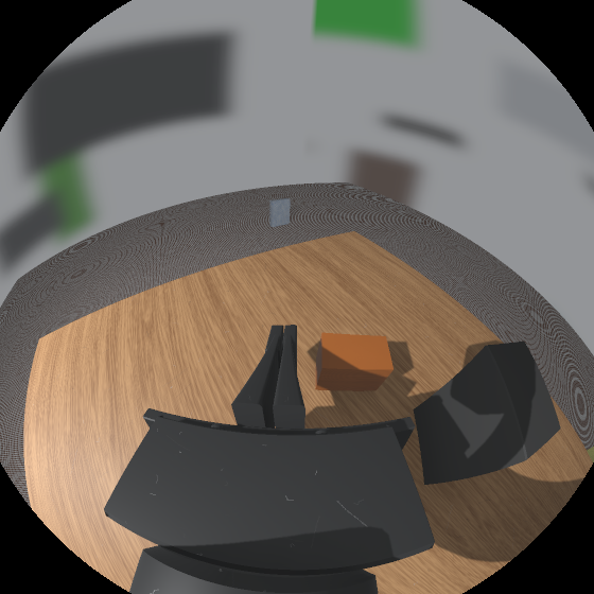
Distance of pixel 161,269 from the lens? Approximately 178.4 centimetres.
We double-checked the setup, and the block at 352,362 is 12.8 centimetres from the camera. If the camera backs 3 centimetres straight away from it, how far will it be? That would be 15.8 centimetres.
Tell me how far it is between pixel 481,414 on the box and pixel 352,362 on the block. Straight line: 8.6 centimetres.
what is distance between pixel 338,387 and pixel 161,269 I get 216 centimetres.
